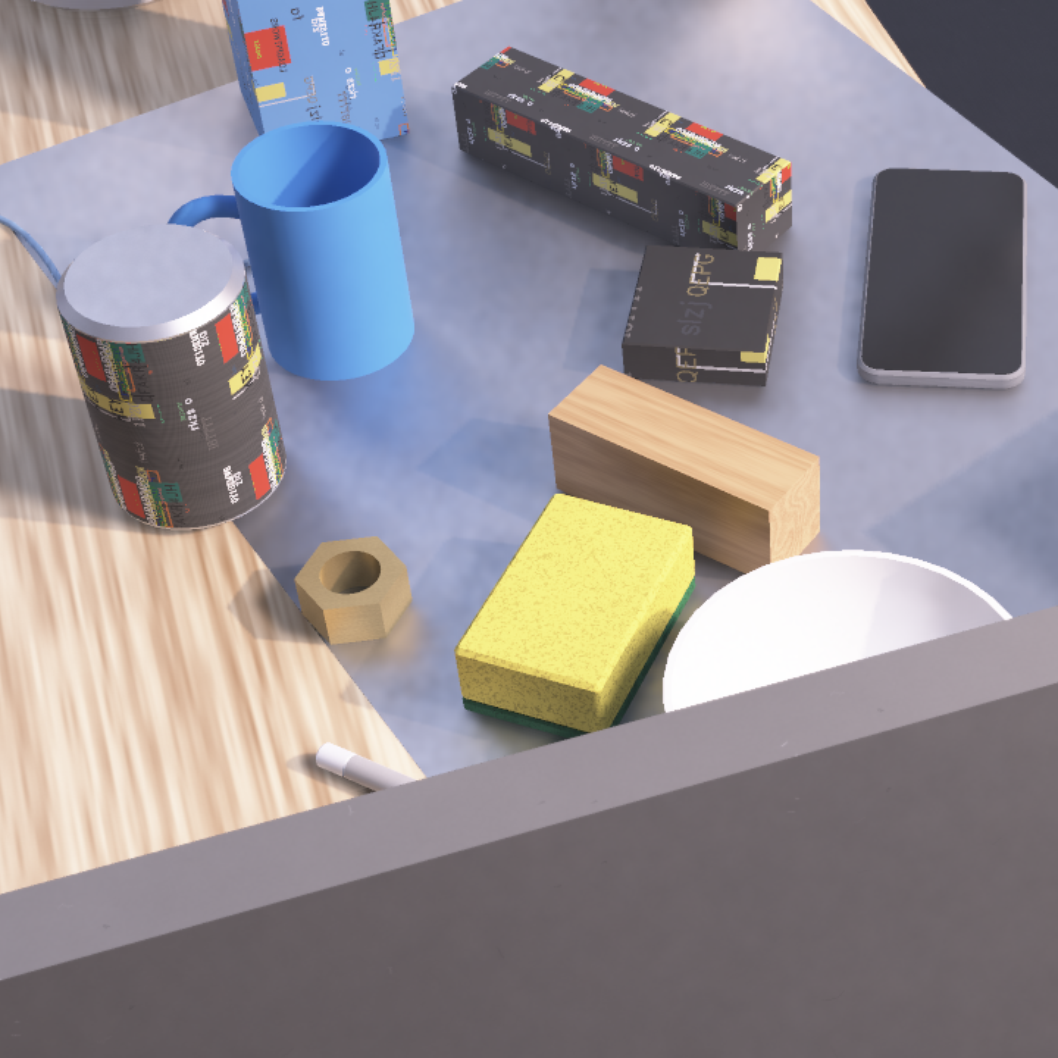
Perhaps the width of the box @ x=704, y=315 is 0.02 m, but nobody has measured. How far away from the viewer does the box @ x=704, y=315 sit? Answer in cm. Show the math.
True span ≈ 6.6 cm
Edges: (631, 310), (776, 319)
Apparent span = sqrt((776 - 631)^2 + (319 - 310)^2) = 145 px
Focal length ≈ 2360 px
Depth = focal length * true span / apparent span = 2360 * 6.6 / 145 = 107.4 cm
